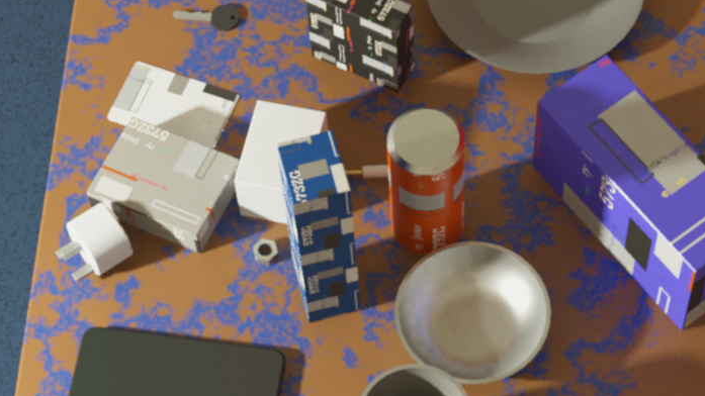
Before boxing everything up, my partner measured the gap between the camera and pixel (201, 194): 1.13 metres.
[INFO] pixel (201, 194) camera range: 1.13 metres.
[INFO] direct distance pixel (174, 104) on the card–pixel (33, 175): 0.71 metres.
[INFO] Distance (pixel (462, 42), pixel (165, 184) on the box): 0.19 metres.
